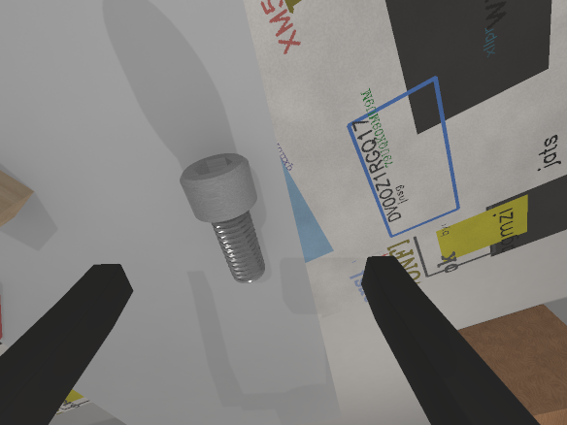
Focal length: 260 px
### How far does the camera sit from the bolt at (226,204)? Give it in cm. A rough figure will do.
11 centimetres

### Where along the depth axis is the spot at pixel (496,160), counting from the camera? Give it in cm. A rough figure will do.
14 centimetres

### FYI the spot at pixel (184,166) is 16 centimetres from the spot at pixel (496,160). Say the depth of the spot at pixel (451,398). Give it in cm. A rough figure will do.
5 centimetres

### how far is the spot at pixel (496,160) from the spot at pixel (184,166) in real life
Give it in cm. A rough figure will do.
16 centimetres

